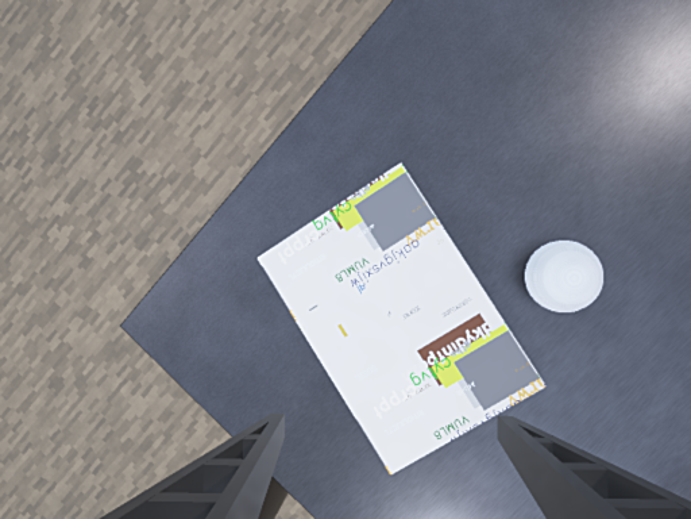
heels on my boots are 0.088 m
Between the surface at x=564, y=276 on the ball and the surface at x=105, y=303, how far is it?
1.447 m
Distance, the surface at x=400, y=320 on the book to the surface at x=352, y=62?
0.233 m
